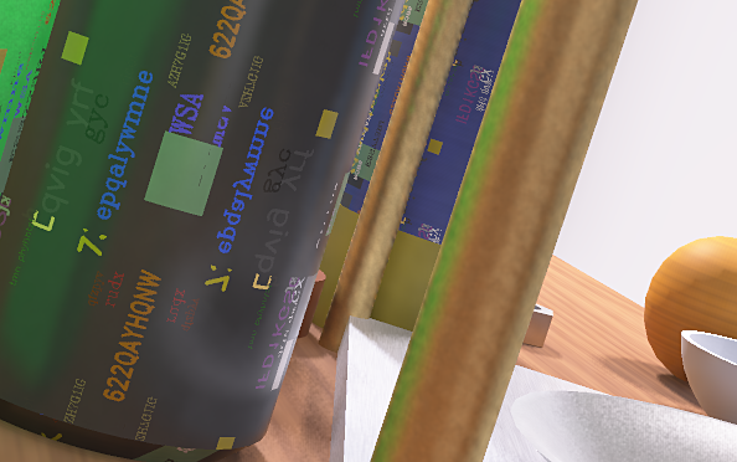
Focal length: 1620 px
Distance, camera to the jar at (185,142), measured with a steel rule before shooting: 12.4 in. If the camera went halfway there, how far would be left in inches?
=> 6.2 in.
